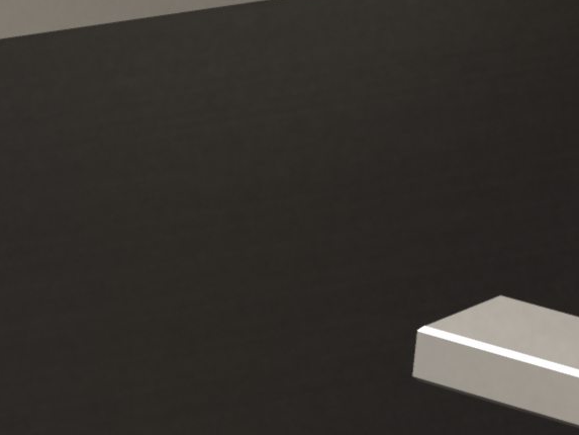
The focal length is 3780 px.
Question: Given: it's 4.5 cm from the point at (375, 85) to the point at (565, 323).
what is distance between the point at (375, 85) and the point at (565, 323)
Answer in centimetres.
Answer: 4.5

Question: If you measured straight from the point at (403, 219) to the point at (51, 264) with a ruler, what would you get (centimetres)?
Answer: 4

